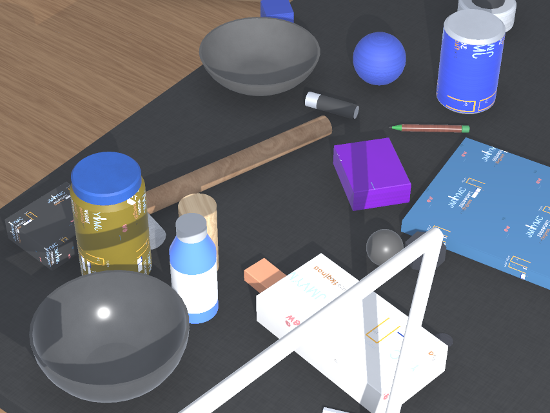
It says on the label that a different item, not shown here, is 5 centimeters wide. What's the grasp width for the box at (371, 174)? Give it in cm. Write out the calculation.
Depth ≈ 142.2 cm
Endpoints: (339, 178), (403, 169)
Size in the image = √((403 - 339)² + (178 - 169)²) = 65 px
Focal length ≈ 1250 px
Physical size = depth × size in the image / focal length = 142.2 × 65 / 1250 = 7.4 cm
